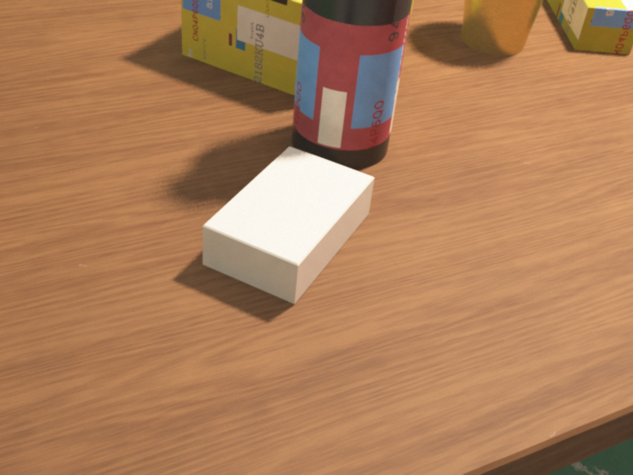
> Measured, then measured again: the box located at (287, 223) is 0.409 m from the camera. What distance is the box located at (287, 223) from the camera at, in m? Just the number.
0.409
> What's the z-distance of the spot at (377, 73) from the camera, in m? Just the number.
0.46
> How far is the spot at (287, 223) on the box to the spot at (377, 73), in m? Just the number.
0.113
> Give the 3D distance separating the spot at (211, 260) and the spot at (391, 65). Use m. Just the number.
0.157
